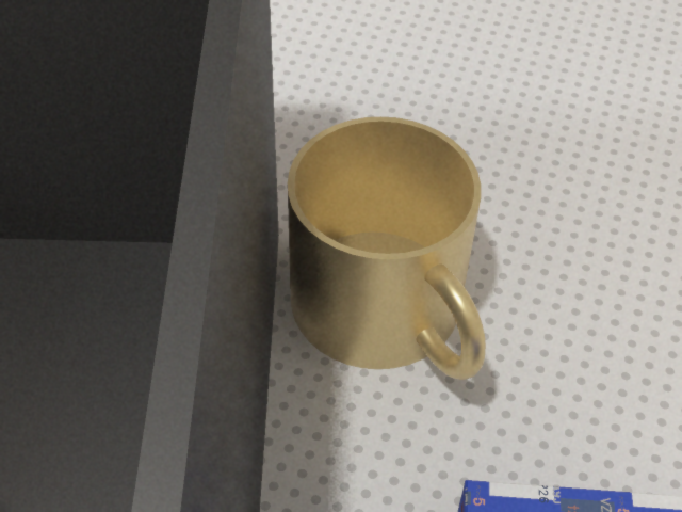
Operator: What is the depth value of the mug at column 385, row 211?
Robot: 20.4 in.
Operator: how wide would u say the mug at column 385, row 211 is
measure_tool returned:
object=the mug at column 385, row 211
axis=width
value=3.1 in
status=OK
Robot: 3.1 in.
